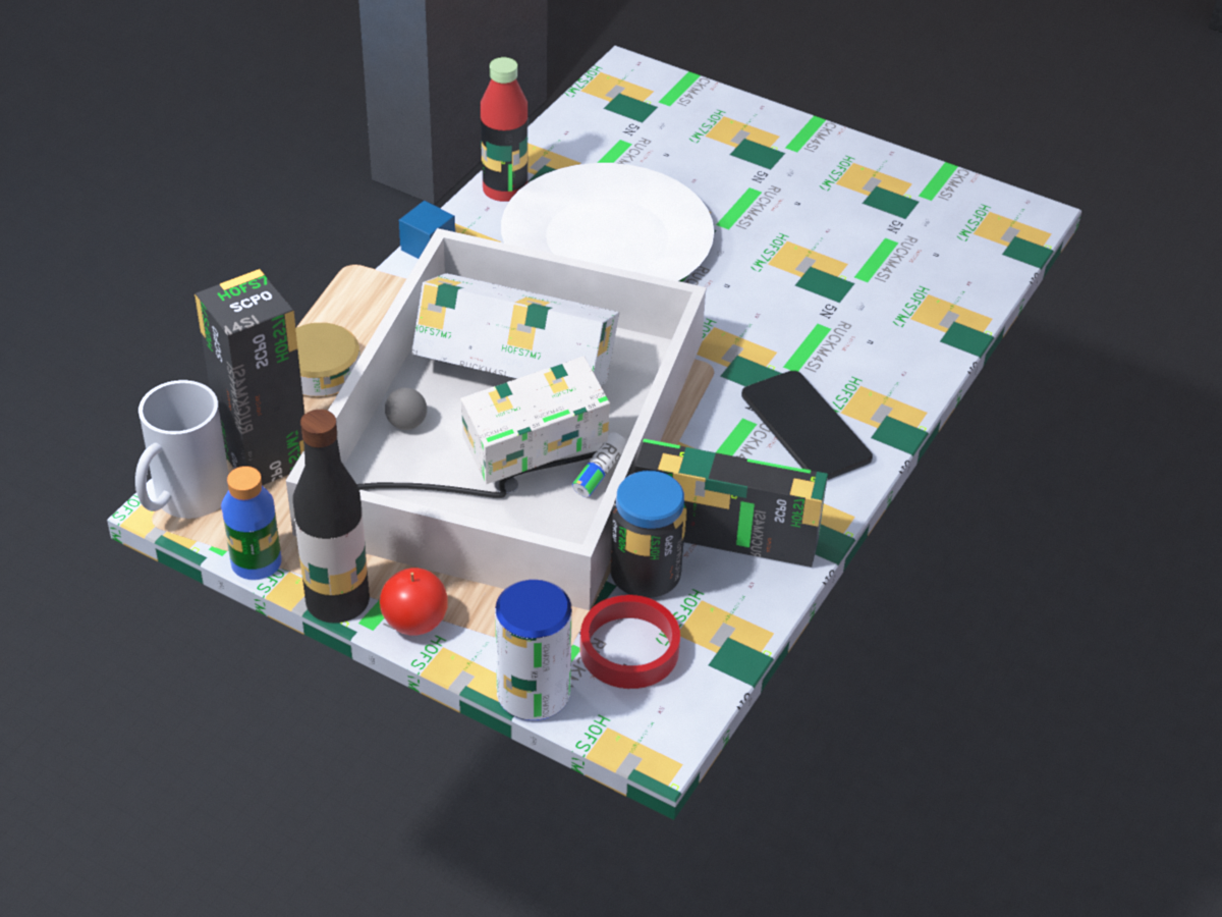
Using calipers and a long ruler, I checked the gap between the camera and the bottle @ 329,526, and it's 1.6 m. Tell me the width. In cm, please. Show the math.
Depth: about 160.0 cm (as stated)
Edges: (296, 519), (361, 512)
Apparent size = sqrt((361 - 296)^2 + (519 - 512)^2) = 65 px
Focal length: about 1980 px
Actual size = depth * apparent size / focal length = 160.0 * 65 / 1980 = 5.3 cm
